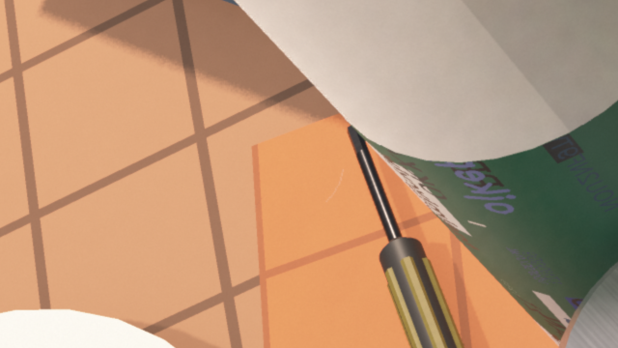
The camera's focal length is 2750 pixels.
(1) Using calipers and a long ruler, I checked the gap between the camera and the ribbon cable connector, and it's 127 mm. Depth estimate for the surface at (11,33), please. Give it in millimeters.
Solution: 844 mm
